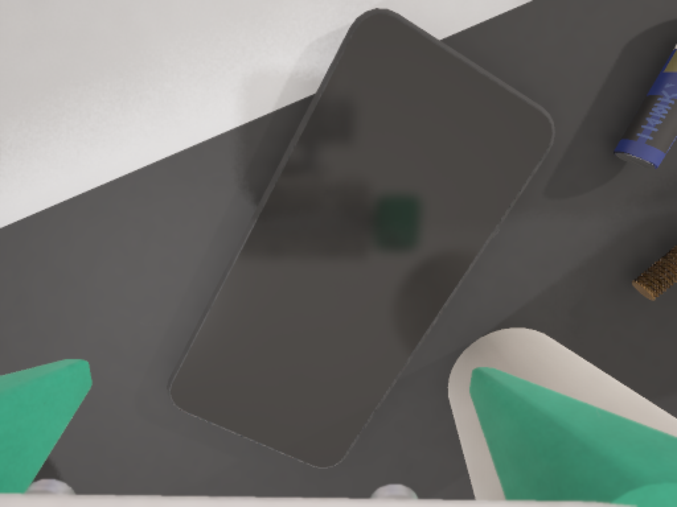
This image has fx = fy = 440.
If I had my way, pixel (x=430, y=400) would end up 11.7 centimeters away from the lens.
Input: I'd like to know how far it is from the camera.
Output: Around 18.3 centimeters
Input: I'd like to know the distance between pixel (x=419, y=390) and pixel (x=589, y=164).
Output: Around 10.7 centimeters
